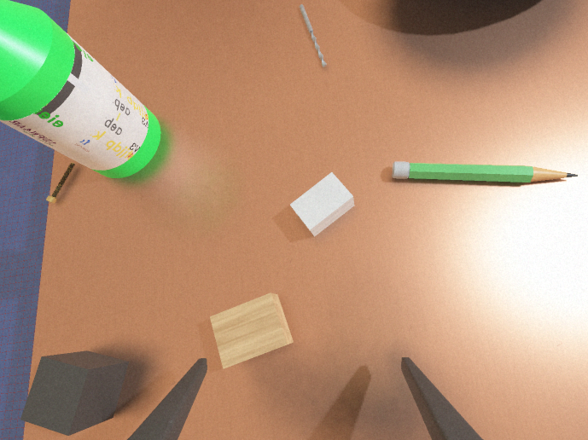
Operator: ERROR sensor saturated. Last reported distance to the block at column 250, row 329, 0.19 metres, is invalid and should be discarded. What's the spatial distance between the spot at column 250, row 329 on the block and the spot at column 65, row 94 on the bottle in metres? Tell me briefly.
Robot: 0.16 metres
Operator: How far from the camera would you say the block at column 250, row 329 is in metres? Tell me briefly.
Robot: Approximately 0.185 metres.
